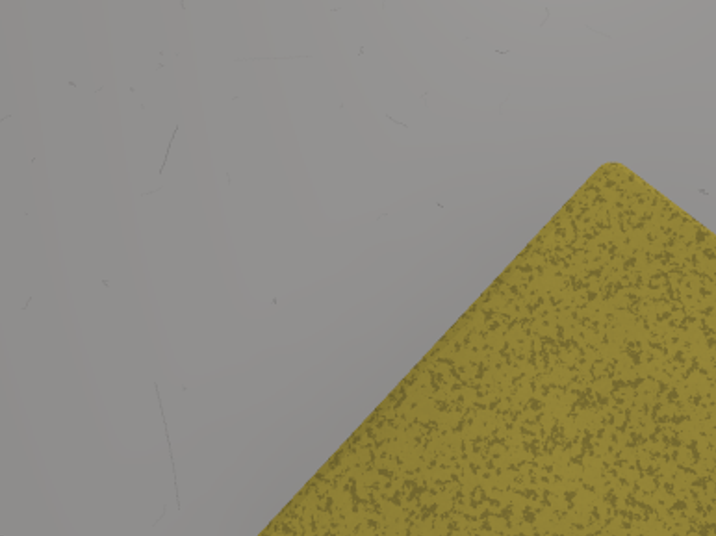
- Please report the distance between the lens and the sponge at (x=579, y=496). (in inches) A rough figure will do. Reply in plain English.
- In camera coordinates, the sponge at (x=579, y=496) has a depth of 5 in.
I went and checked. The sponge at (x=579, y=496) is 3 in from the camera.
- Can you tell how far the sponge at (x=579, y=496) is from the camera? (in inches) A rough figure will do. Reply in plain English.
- Relative to the camera, the sponge at (x=579, y=496) sits at a depth of 3 in.
